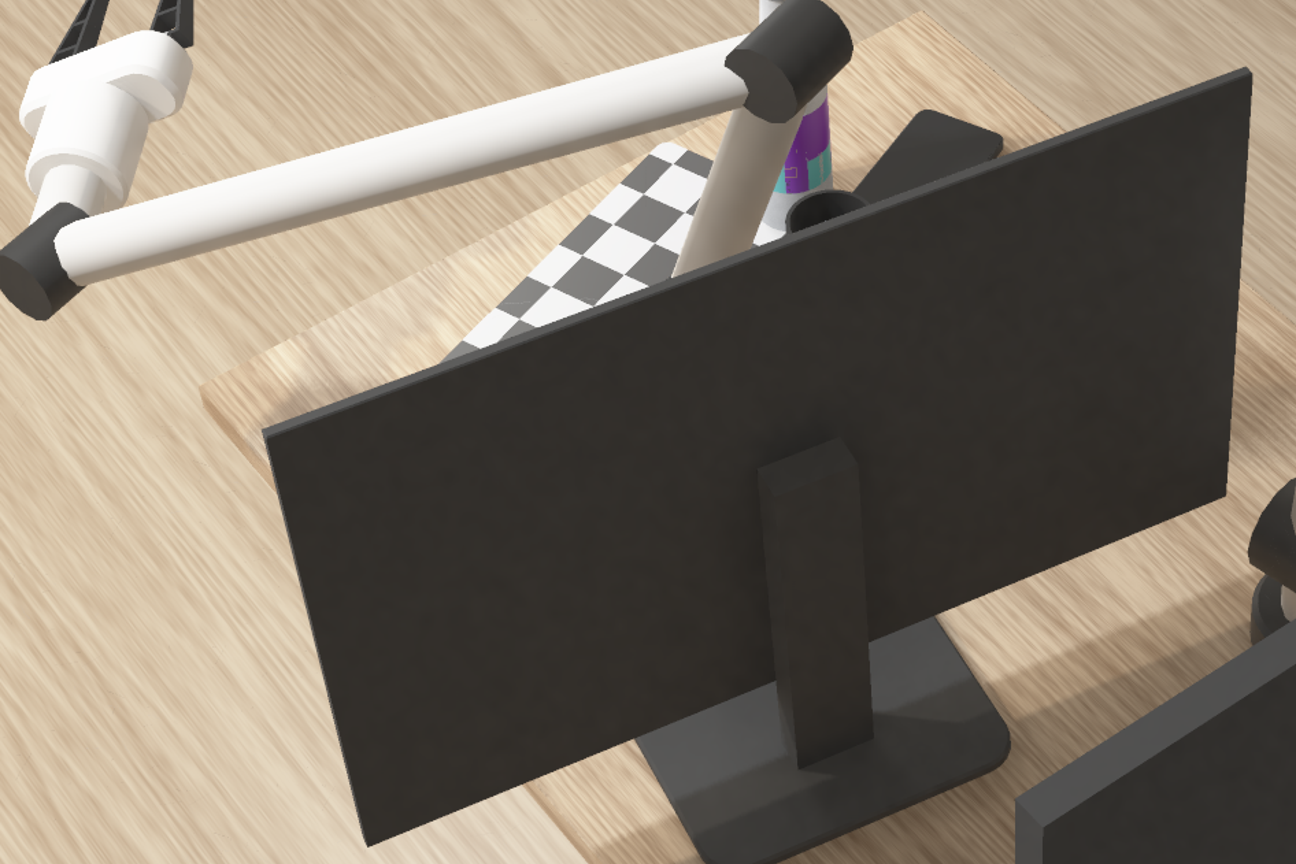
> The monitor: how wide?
about 2ft
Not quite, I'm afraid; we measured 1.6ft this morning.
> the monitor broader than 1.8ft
no
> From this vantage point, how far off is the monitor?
about 5.2ft
